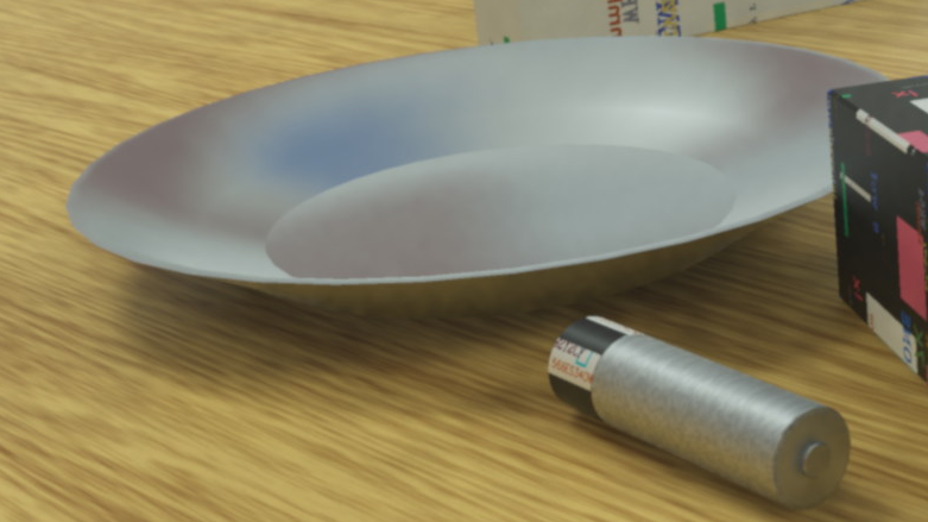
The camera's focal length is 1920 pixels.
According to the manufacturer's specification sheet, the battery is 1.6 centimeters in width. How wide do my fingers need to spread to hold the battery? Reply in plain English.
1.6 centimeters wide.
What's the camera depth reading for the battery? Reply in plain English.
30.4 centimeters.
